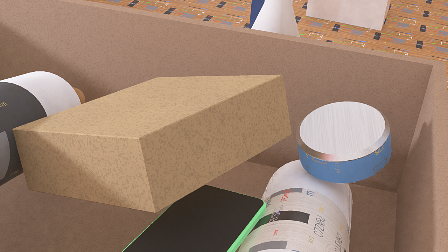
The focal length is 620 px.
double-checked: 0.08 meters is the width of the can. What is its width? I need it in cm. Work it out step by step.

Physical size: about 8.0 cm (given)
There's nothing to calculate: the width is 8.0 cm.
